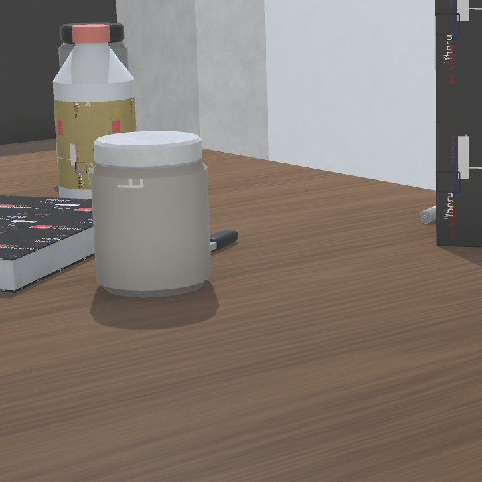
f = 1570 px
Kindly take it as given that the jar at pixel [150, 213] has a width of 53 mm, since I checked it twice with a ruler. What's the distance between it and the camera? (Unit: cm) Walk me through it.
Physical size = 5.3 cm (as stated)
Opposite edges: (93, 216), (208, 211)
Size in pixels = √((208 − 93)² + (216 − 211)²) = 115 px
Distance = focal length × physical size ÷ size in pixels = 1570 × 5.3 ÷ 115 = 72.4 cm
